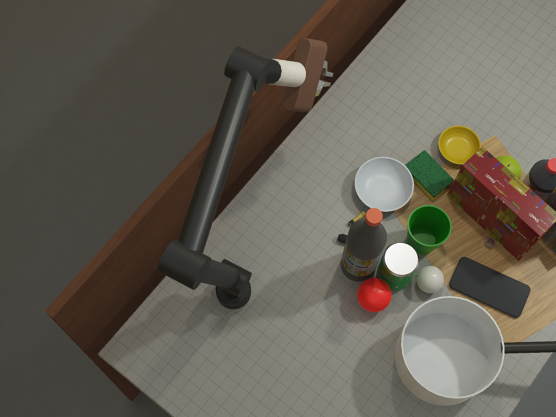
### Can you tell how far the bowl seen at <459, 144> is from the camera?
~1.98 metres

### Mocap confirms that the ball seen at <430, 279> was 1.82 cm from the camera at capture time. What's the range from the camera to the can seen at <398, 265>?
~1.77 metres

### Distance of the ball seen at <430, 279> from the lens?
I think there's been a mix-up: it looks like 1.82 metres, not 1.82 cm.

